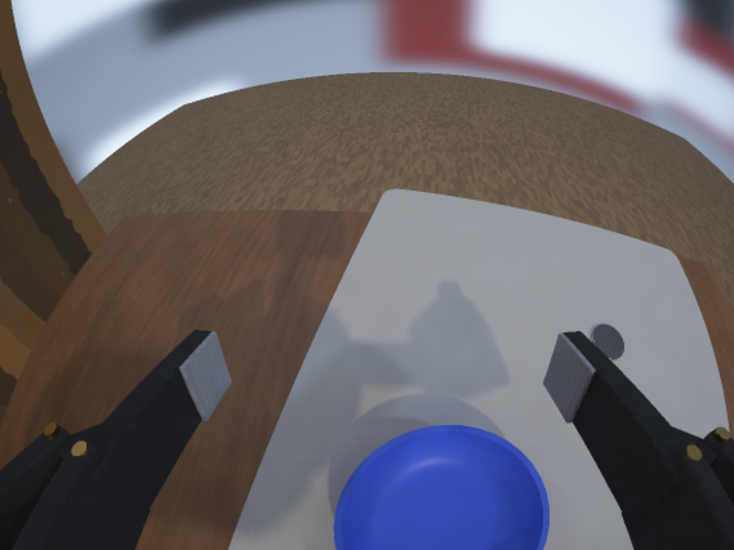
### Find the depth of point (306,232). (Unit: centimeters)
22.7 centimeters.

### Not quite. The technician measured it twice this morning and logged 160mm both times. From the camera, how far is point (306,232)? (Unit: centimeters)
16 centimeters.

